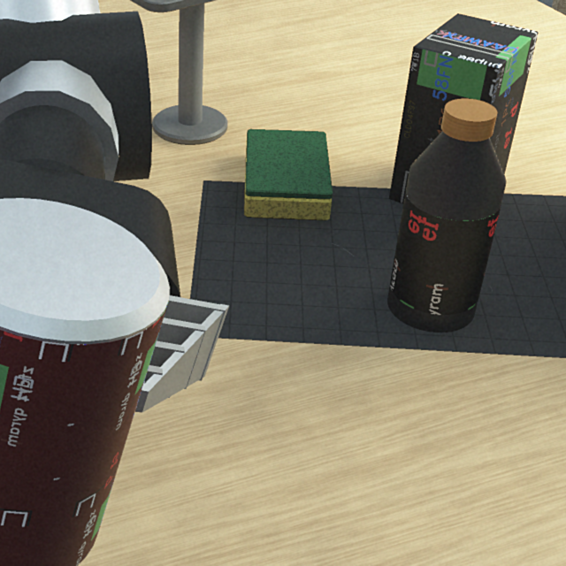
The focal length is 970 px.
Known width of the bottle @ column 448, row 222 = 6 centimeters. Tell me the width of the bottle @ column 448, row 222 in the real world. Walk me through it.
Real size: about 6.0 cm, as given
There's nothing to calculate: the width is 6.0 cm.
